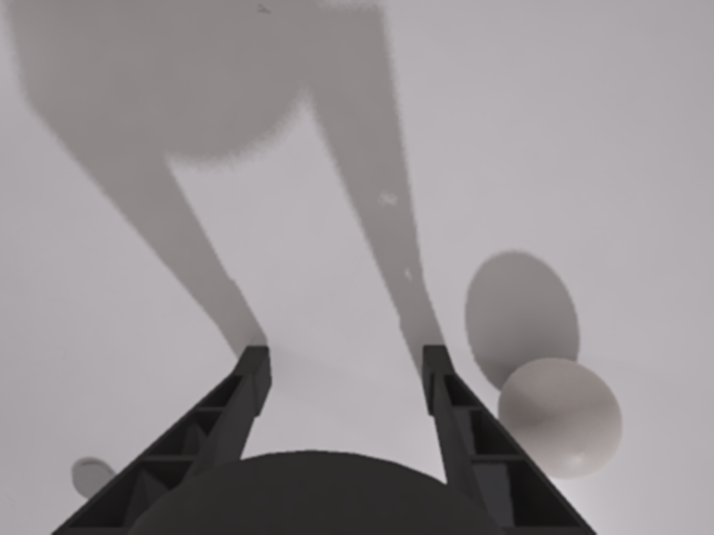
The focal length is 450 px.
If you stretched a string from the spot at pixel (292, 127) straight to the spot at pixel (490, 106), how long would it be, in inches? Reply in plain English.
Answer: Straight-line distance, the spot at pixel (292, 127) to the spot at pixel (490, 106): 2.7 inches.
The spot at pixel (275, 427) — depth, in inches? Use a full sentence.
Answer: The spot at pixel (275, 427) sits 7.5 inches from the camera.
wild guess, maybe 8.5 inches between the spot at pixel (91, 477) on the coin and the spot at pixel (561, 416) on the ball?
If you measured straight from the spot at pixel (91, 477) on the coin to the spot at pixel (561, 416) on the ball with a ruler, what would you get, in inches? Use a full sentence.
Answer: The 3D distance between the spot at pixel (91, 477) on the coin and the spot at pixel (561, 416) on the ball comes to 7.8 inches.
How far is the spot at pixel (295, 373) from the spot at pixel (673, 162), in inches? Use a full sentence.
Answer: The 3D distance between the spot at pixel (295, 373) and the spot at pixel (673, 162) comes to 6.3 inches.
